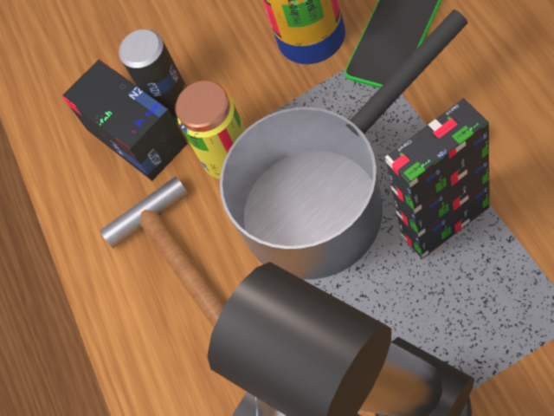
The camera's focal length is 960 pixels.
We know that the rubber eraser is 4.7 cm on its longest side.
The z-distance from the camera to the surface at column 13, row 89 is 128 cm.
